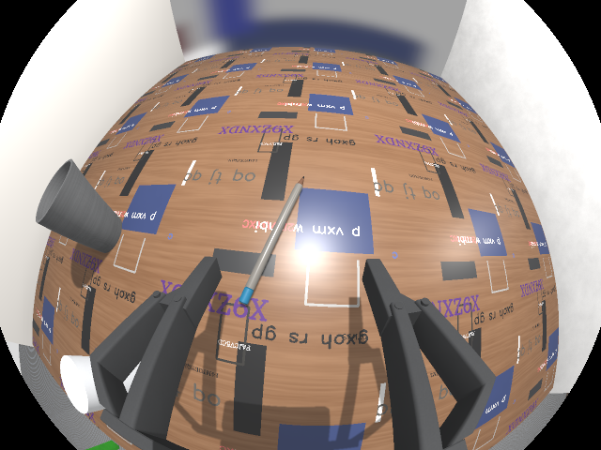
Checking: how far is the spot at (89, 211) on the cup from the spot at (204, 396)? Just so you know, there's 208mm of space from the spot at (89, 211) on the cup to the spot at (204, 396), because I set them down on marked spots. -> 208mm
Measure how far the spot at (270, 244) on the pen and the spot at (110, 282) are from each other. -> 202mm
